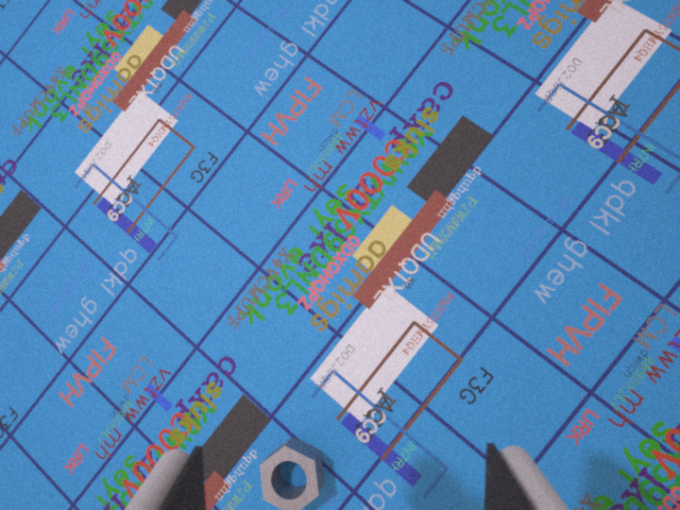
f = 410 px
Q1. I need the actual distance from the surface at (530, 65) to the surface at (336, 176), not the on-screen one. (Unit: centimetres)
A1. Around 10.8 cm.

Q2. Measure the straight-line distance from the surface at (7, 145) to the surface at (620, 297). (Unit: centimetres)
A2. Approximately 33.6 cm.

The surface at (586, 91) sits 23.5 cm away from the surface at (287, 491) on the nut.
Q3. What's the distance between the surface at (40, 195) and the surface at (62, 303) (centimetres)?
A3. I get 6.5 cm.

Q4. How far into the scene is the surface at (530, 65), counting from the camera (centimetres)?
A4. 20.2 cm from the camera.

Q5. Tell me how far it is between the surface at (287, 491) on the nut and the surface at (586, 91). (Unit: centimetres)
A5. The stated value is 23.5 cm.

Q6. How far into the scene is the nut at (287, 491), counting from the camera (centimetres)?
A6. 19.2 cm.

